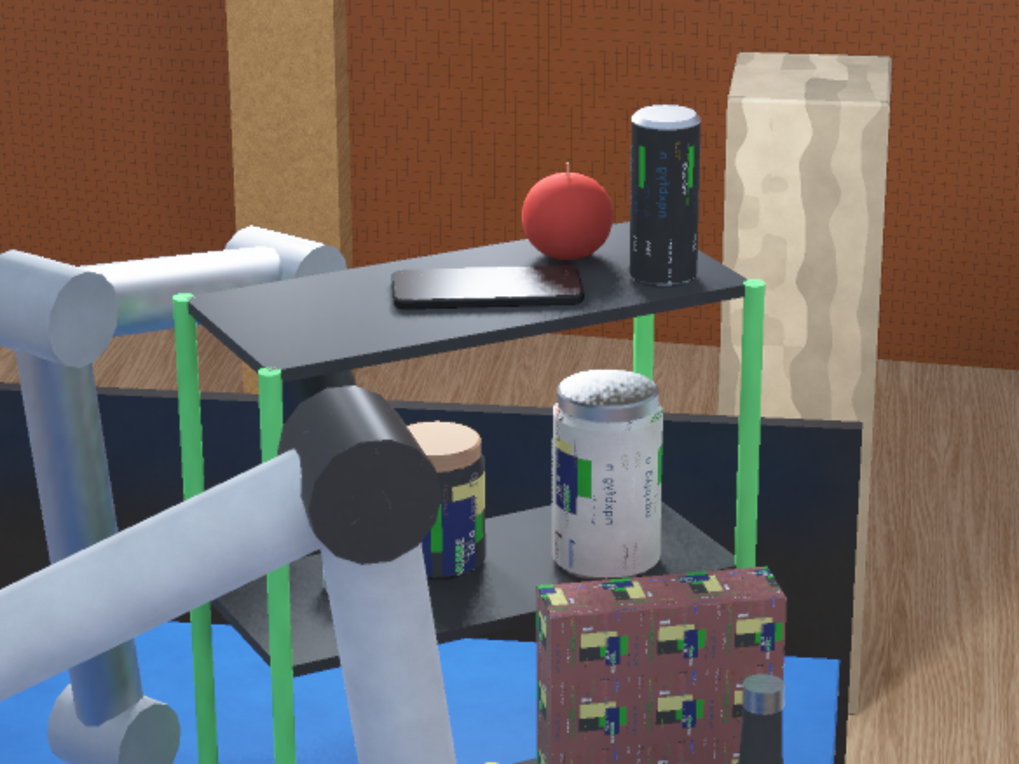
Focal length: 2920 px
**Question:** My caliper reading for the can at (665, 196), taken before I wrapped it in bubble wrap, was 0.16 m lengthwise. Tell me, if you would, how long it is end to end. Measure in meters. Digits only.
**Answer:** 0.16

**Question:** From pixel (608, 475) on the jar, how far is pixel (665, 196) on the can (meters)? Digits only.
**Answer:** 0.26

